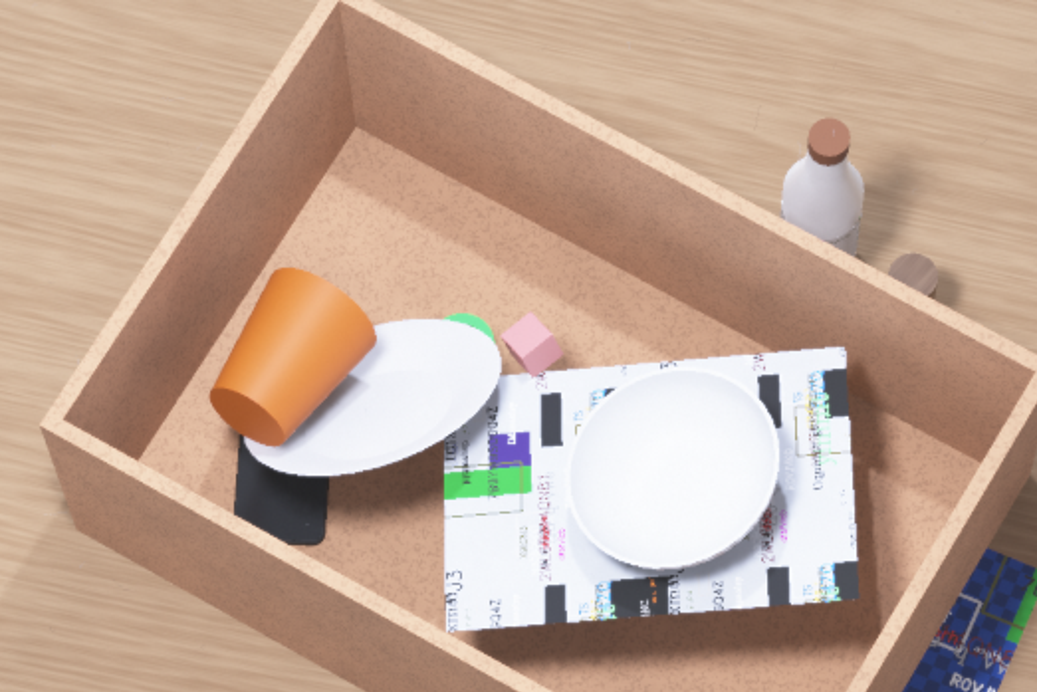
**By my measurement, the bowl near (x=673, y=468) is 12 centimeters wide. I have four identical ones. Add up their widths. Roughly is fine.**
48 centimeters

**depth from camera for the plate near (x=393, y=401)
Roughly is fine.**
roughly 257 centimeters

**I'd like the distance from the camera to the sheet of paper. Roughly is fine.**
roughly 251 centimeters

